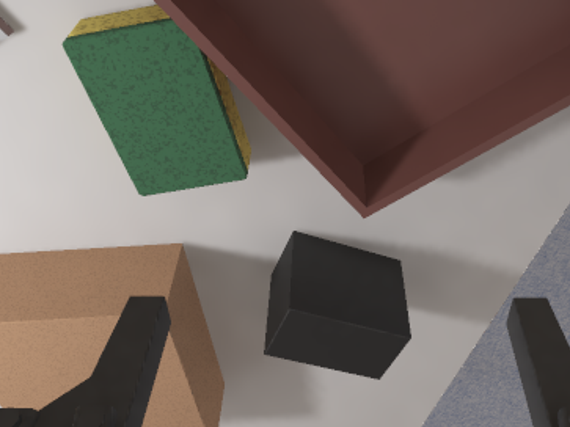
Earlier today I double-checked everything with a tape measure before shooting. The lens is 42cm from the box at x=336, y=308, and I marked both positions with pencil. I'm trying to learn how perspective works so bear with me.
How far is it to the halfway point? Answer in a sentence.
That comes to 21cm.
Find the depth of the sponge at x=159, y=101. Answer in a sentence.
Relative to the camera, the sponge at x=159, y=101 sits at a depth of 35.7cm.
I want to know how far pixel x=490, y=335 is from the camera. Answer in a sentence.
In camera coordinates, pixel x=490, y=335 has a depth of 163.6cm.
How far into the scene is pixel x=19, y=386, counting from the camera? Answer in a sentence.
The depth at pixel x=19, y=386 is 48.8cm.
